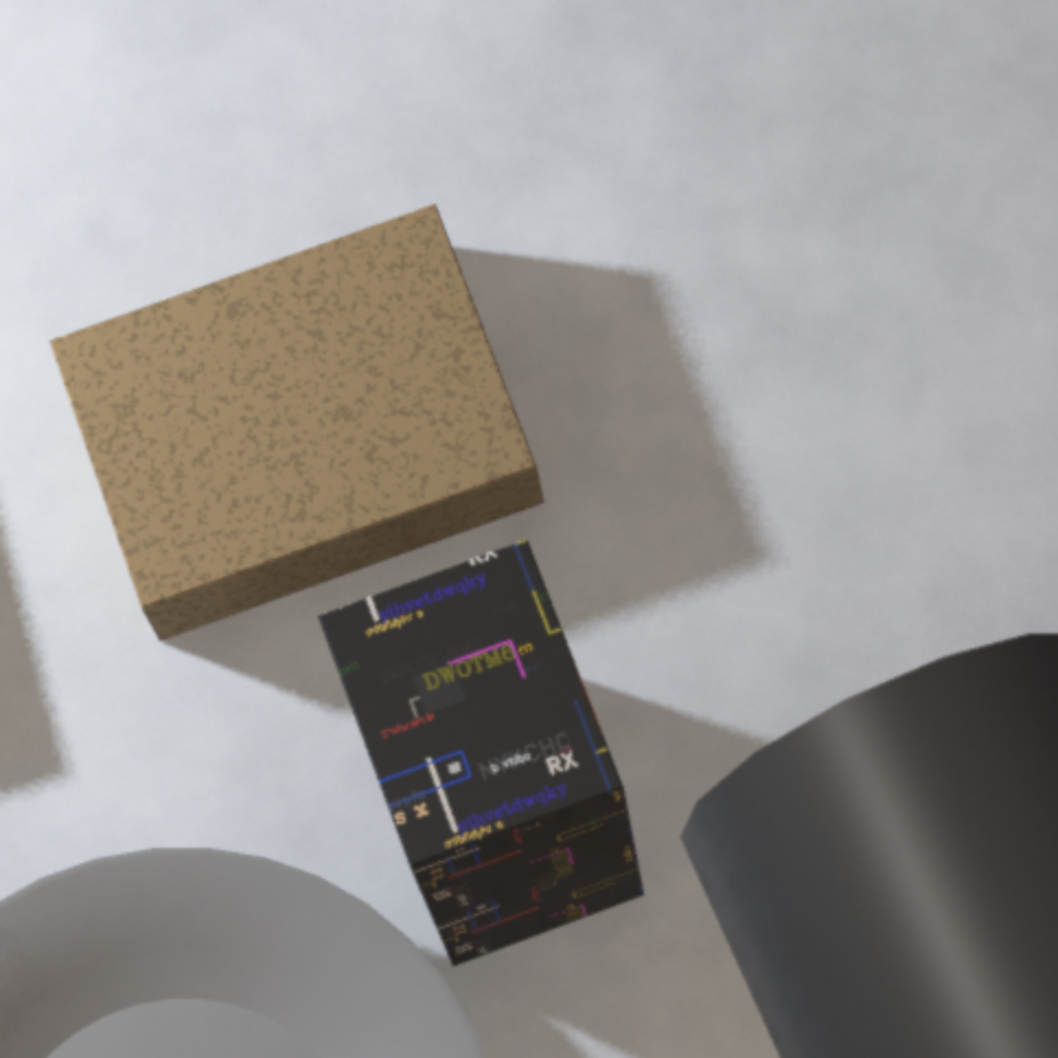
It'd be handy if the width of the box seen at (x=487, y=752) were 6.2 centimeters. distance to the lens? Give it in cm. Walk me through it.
Real size ≈ 6.5 cm
Opposite edges: (382, 792), (593, 714)
Apparent size = √((593 - 382)² + (792 - 714)²) = 225 px
Focal length ≈ 3580 px
Depth = focal length × real size / apparent size = 3580 × 6.5 / 225 = 103.4 cm
